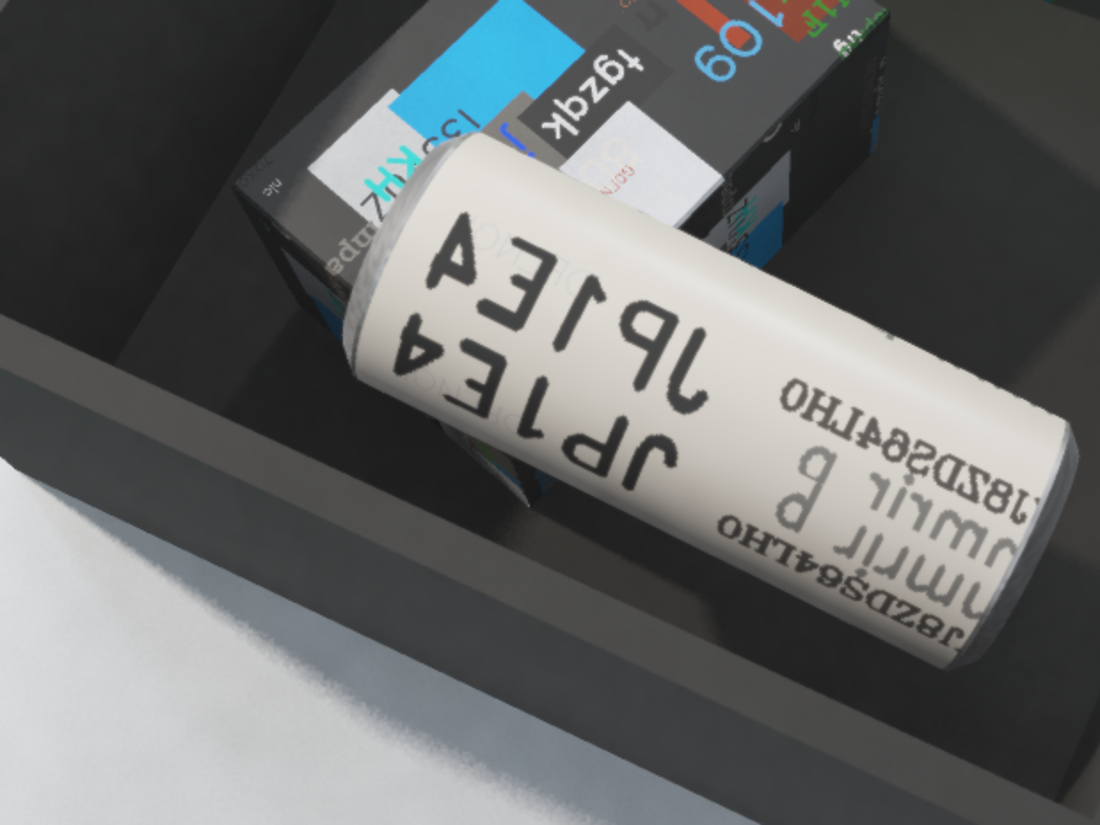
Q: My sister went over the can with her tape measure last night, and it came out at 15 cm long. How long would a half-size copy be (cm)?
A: 7.5cm
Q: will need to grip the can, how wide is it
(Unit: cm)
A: Approx. 5.8cm
